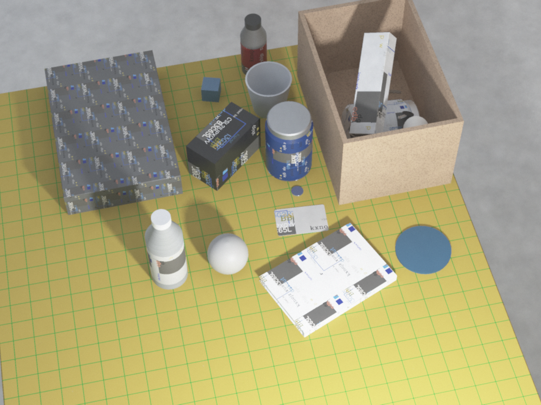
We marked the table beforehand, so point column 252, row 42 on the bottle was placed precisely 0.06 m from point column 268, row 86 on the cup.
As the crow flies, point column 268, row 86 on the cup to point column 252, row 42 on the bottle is 0.06 m.
